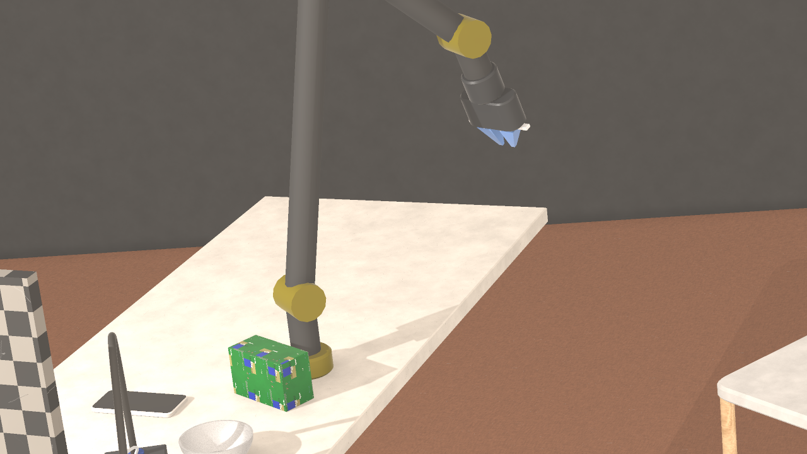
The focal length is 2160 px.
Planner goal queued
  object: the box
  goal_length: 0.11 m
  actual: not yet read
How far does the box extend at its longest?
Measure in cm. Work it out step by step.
Depth: about 332.3 cm
Edge pixels: (229, 359), (312, 386)
Span in pixels = sqrt((312 - 229)^2 + (386 - 359)^2) = 87 px
Physical span = depth * span in pixels / focal length = 332.3 * 87 / 2160 = 13.4 cm
